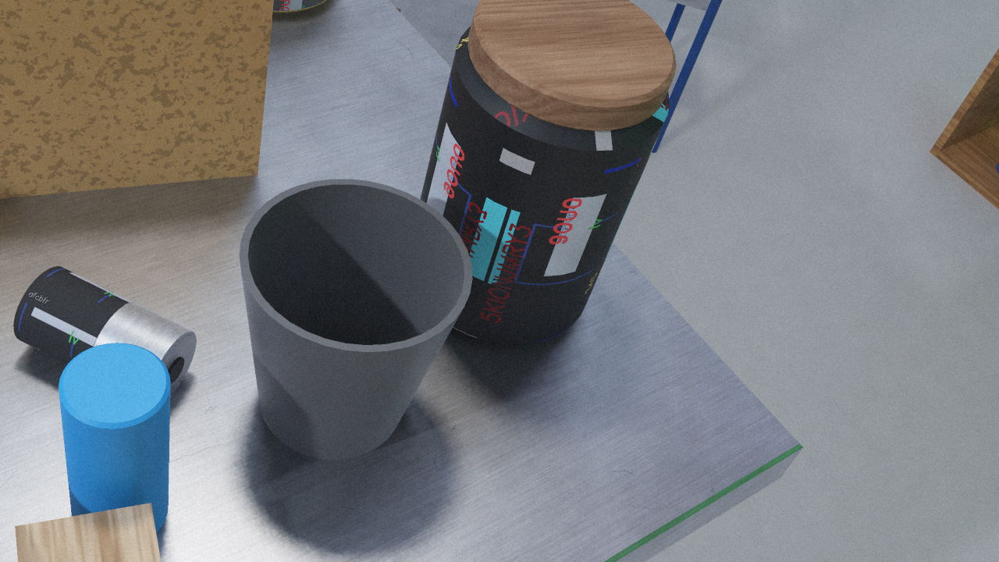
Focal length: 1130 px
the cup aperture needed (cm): 7.7
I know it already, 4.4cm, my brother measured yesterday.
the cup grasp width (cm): 4.4
